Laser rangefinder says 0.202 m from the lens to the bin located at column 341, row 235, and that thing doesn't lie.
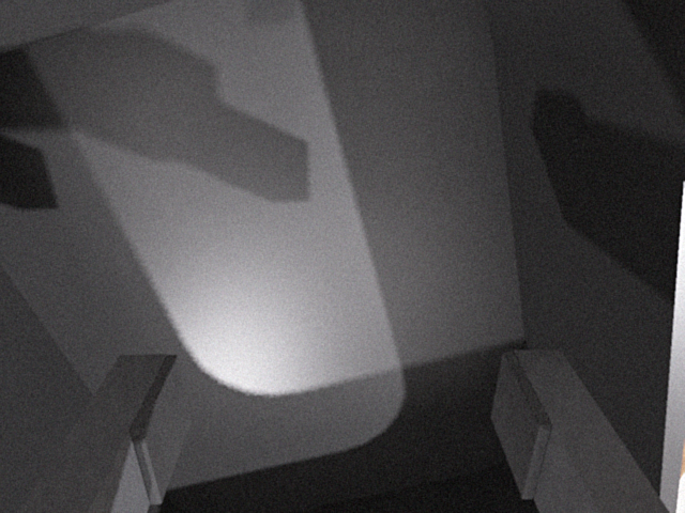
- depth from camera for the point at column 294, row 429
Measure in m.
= 0.254
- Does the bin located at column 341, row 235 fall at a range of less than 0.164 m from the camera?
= no
